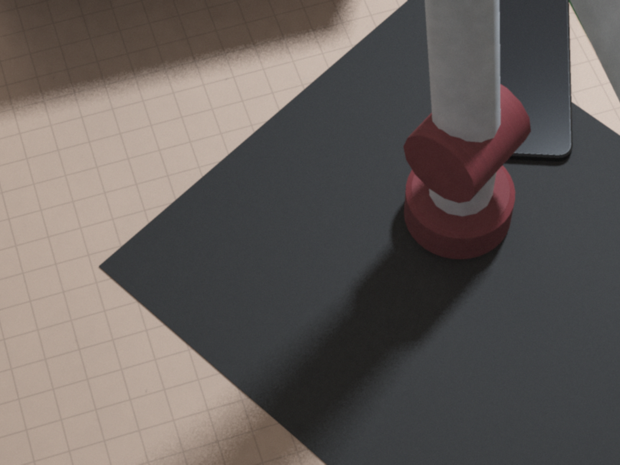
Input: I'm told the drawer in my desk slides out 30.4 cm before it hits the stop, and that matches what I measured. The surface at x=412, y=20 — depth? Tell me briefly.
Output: Depth: 119.1 cm.
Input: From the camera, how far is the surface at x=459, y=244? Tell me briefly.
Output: 105.9 cm or so.
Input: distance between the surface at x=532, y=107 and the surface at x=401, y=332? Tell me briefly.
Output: approx 20.6 cm
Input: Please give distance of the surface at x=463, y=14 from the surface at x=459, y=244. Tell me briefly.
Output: About 21.3 cm, straight-line.
